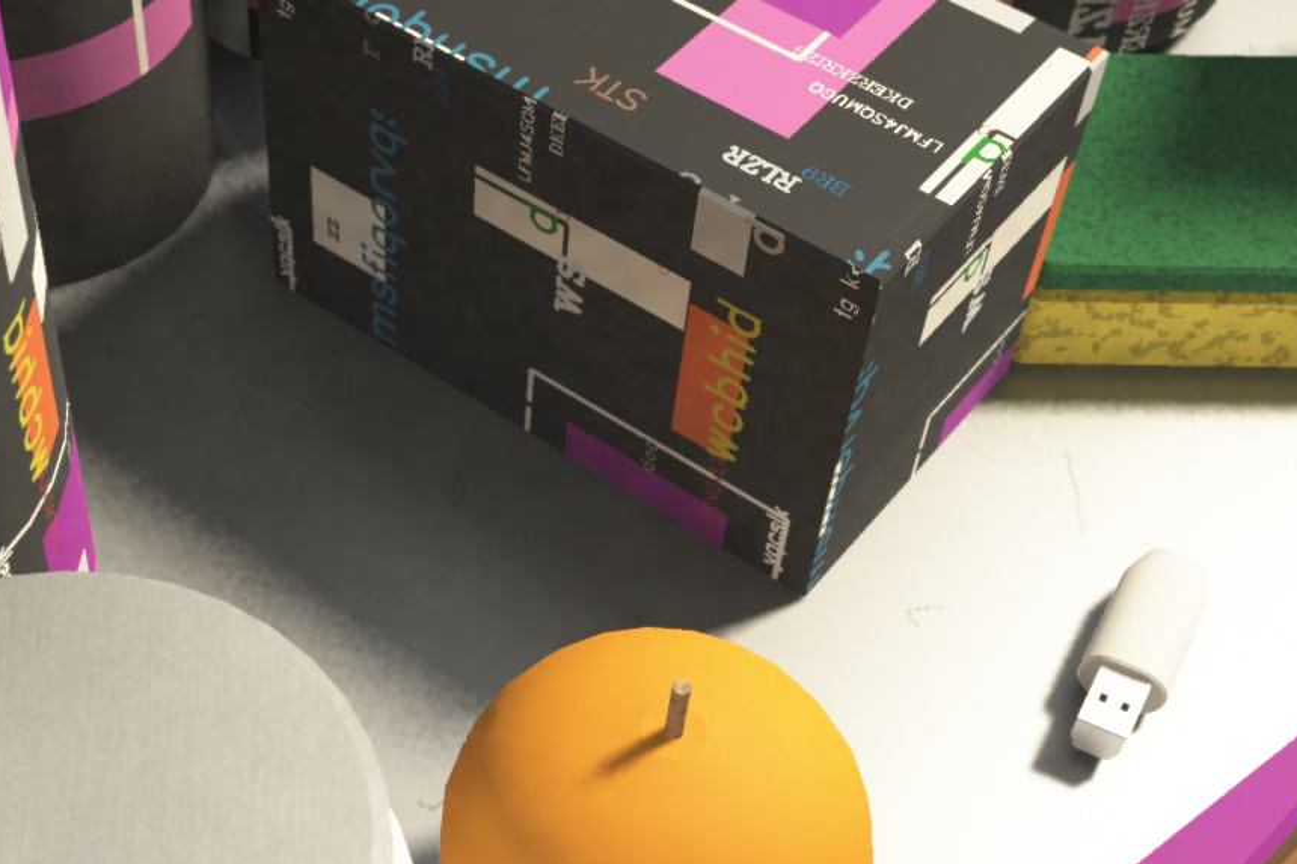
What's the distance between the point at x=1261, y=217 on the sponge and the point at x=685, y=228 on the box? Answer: Around 124 mm.
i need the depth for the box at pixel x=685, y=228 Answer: I'd say 324 mm.
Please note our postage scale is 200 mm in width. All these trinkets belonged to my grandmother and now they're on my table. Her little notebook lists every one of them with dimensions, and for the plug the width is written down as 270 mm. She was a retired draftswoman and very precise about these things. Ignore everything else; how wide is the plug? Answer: About 14 mm, going by the photo. Is 270 mm a typo?
